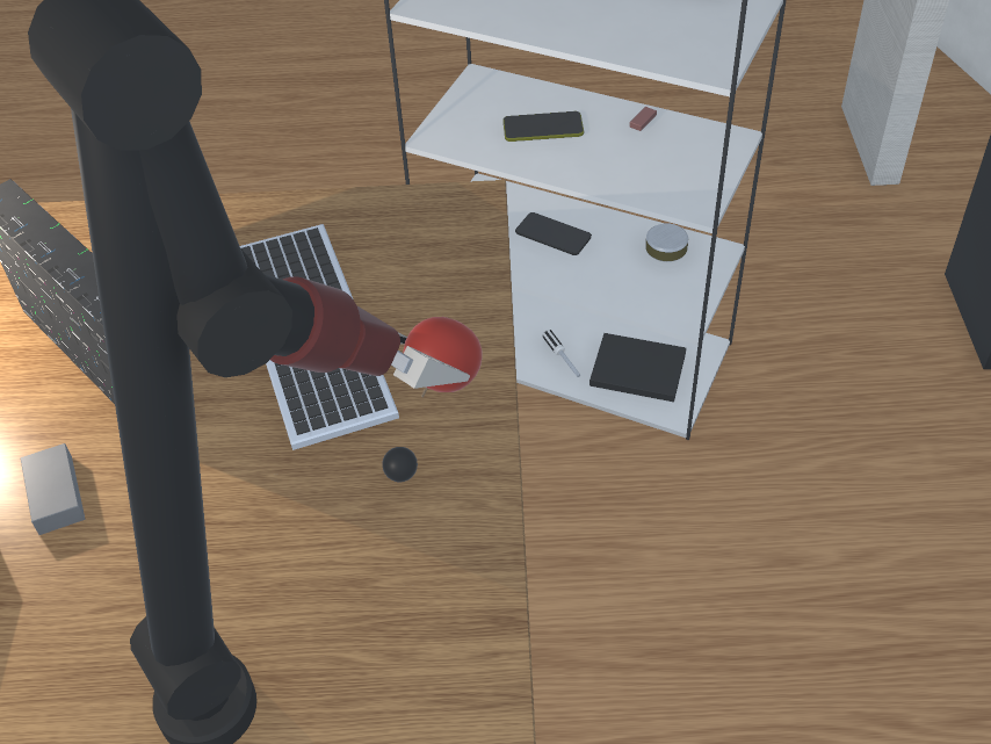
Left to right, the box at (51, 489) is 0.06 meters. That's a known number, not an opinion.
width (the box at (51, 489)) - 0.06 meters.
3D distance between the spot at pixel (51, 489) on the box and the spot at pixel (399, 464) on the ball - 0.42 meters.
